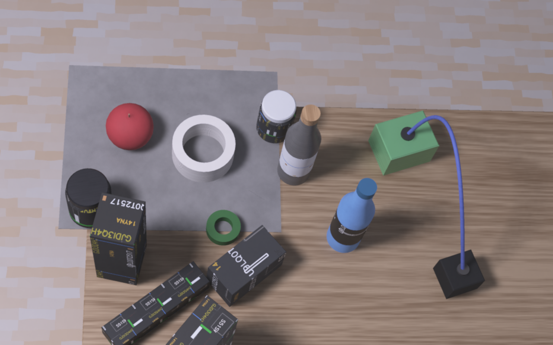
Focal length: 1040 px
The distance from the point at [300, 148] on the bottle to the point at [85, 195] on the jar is 1.2 ft.
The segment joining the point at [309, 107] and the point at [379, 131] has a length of 0.7 ft.
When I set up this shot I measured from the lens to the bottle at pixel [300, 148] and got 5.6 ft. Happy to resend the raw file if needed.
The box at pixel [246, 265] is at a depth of 5.6 ft.
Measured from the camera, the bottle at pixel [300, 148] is 5.6 ft away.
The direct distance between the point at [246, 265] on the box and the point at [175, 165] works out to 0.8 ft.
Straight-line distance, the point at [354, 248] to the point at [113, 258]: 1.4 ft.
